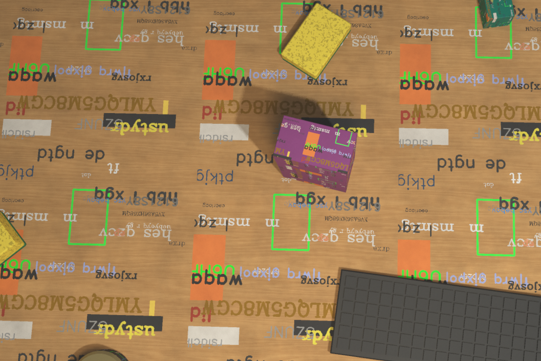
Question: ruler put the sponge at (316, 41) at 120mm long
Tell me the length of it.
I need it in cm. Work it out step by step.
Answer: Actual size ≈ 12.0 cm (from the question)
No estimate is needed, so the answer is 12.0 cm.
